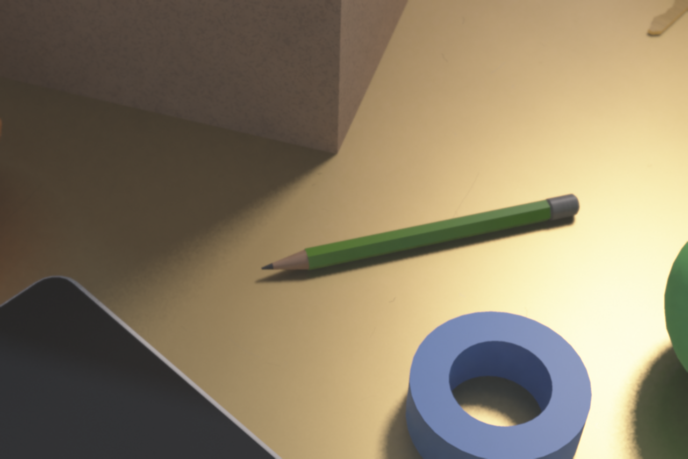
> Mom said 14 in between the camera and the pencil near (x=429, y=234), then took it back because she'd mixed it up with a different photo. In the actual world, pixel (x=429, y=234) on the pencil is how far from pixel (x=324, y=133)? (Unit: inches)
2.5 in.
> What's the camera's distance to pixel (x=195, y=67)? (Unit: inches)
17.1 in.
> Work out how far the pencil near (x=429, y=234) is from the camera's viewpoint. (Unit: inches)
16 in.
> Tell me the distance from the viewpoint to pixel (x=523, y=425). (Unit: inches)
13.3 in.
